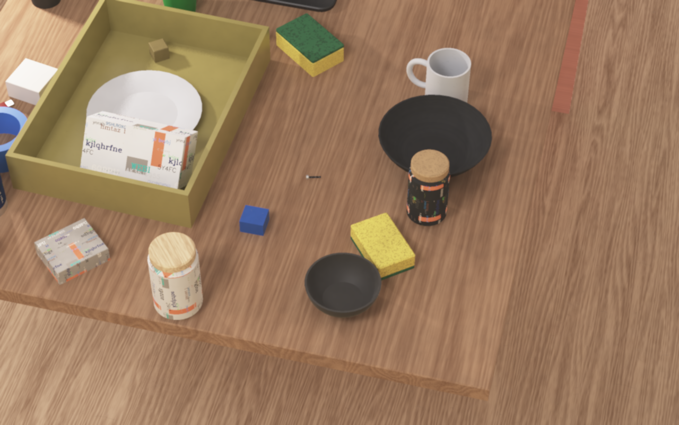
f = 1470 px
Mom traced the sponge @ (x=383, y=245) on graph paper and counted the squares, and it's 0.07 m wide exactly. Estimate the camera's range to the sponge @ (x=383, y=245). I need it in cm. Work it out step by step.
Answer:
Real size ≈ 7.0 cm, as given
Edge pixels: (365, 258), (401, 234)
Size in the image = √((401 - 365)² + (258 - 234)²) = 43 px
Depth = focal length × real size / size in the image = 1470 × 7.0 / 43 = 239.3 cm
